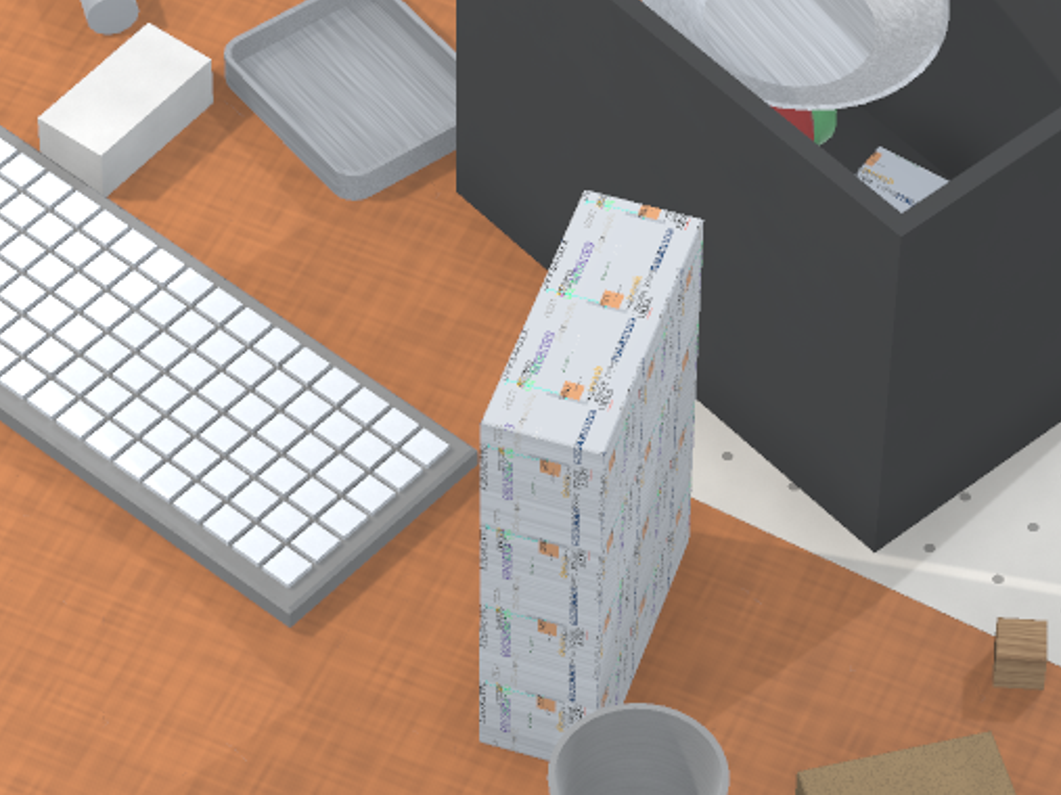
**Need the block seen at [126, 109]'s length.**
Around 0.09m.

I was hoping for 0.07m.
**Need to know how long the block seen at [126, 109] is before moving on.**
Around 0.09m.

